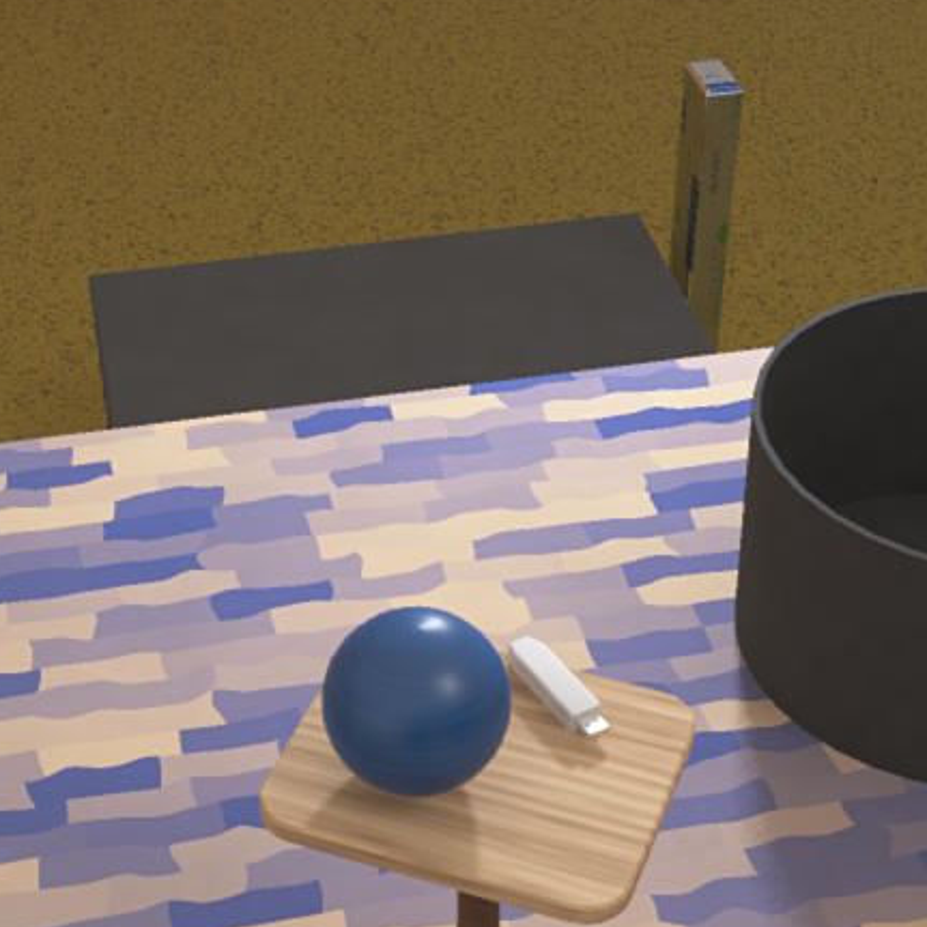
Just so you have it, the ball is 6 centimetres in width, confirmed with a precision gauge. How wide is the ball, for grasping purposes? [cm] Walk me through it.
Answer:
Real size = 6.0 cm (as stated)
No estimate is needed, so the answer is 6.0 cm.
